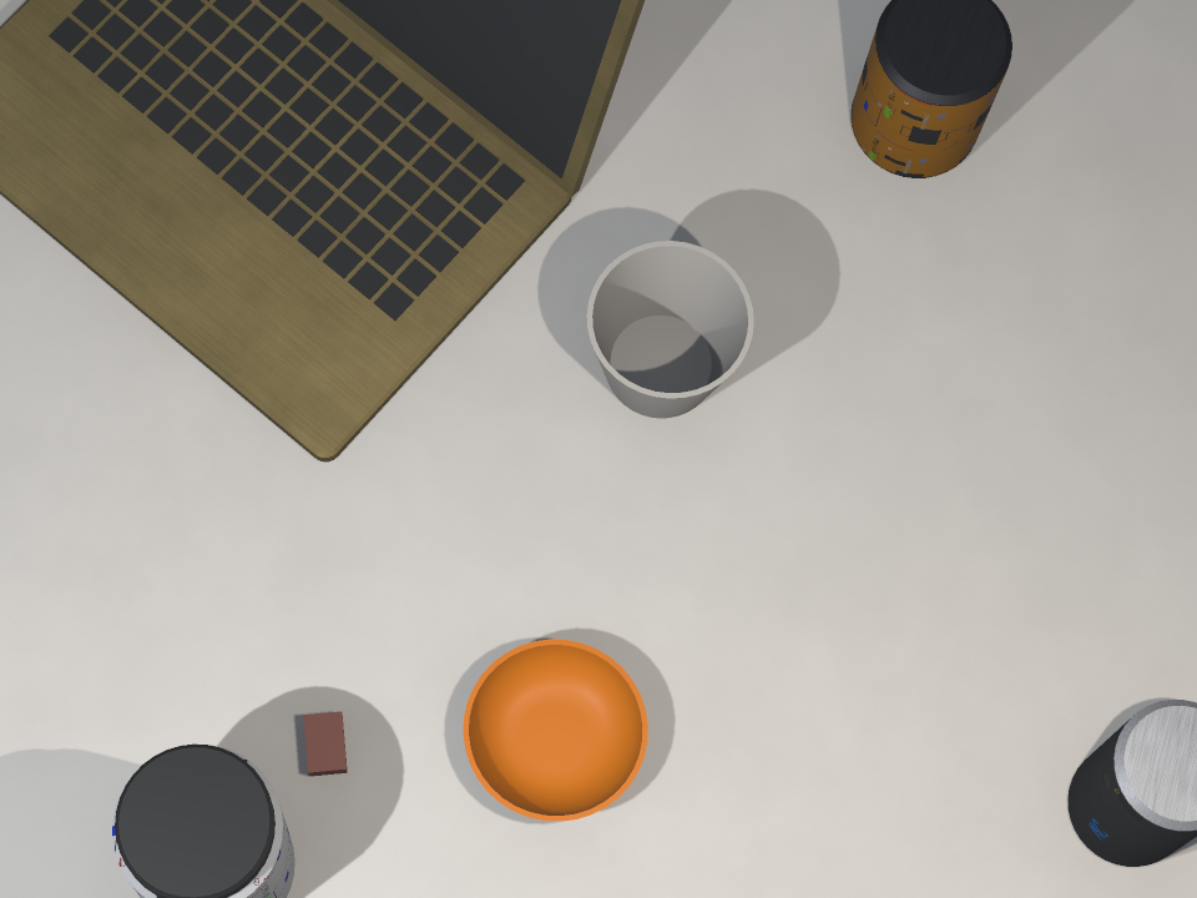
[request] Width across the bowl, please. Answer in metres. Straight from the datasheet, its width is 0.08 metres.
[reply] I'll go with the given 0.08 metres.
